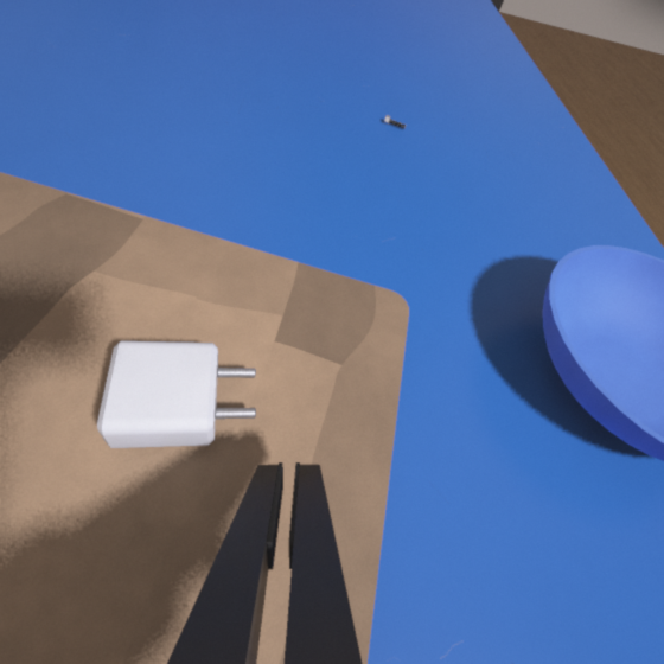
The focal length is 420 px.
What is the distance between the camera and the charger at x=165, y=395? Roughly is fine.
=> 0.16 m.
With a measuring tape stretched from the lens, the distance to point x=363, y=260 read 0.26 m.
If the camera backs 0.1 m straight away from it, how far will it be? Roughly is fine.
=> 0.36 m.
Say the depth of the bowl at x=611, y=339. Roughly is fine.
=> 0.26 m.
